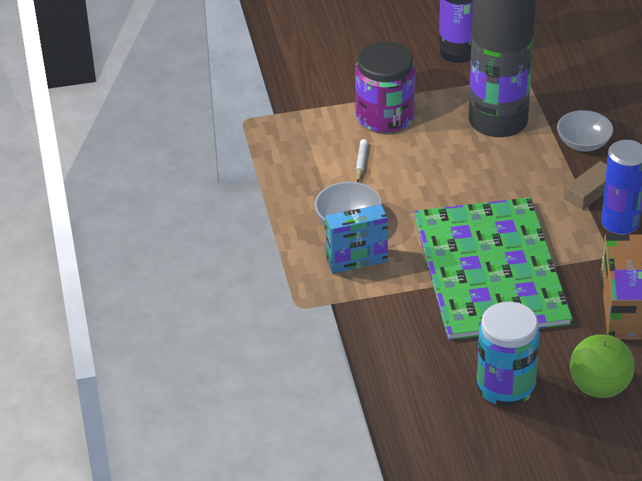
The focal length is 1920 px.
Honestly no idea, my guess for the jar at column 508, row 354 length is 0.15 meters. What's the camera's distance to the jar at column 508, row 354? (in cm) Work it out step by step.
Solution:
Real span: about 13.4 cm
Edge pixels: (505, 405), (510, 302)
Span in pixels = sqrt((510 - 505)^2 + (405 - 302)^2) = 103 px
Distance from the camera = focal length * real span / span in pixels = 1920 * 13.4 / 103 = 249.8 cm
